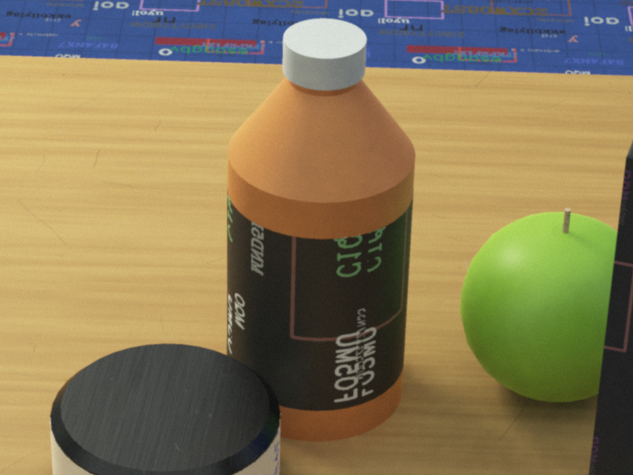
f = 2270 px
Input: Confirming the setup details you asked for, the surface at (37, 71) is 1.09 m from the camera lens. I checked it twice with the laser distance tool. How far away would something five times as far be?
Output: It works out to 5.45 m.
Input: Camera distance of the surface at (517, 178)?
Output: That's 1.019 m.
